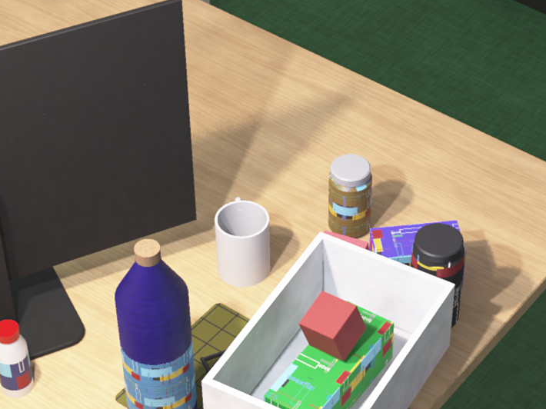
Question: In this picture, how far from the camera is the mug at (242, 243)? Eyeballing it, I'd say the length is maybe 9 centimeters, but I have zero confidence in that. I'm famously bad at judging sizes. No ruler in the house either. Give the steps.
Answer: Actual size ≈ 12.2 cm
Opposite edges: (241, 198), (243, 286)
Size in pixels = sqrt((243 - 241)^2 + (286 - 198)^2) = 88 px
Focal length ≈ 1670 px
Distance = focal length * actual size / size in pixels = 1670 * 12.2 / 88 = 231.5 cm
